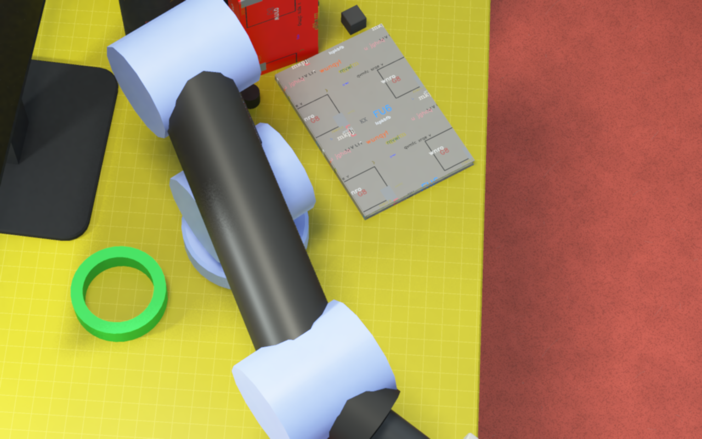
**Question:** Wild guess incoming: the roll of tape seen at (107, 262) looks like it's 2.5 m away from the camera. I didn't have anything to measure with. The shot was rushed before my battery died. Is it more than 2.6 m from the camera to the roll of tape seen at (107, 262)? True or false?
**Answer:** false

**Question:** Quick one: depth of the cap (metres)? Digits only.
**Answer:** 1.9

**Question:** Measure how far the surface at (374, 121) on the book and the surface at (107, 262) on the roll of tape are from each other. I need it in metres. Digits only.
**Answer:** 0.3

